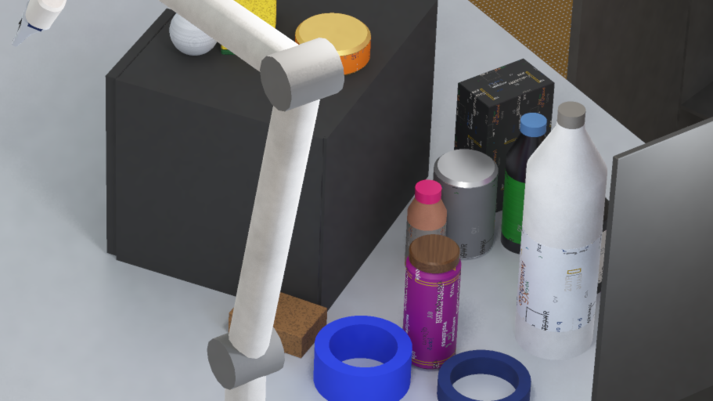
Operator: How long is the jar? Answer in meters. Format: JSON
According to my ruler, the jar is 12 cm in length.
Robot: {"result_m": 0.12}
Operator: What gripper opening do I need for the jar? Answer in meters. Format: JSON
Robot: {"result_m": 0.05}
